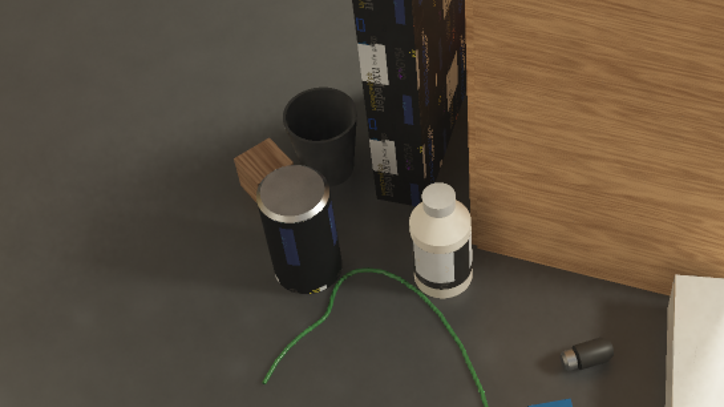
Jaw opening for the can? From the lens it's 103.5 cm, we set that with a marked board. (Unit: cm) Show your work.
Depth ≈ 103.5 cm (given)
Opposite edges: (265, 238), (334, 221)
Size in pixels = √((334 − 265)² + (238 − 221)²) = 71 px
Focal length ≈ 1260 px
Real size = depth × size in pixels / focal length = 103.5 × 71 / 1260 = 5.8 cm
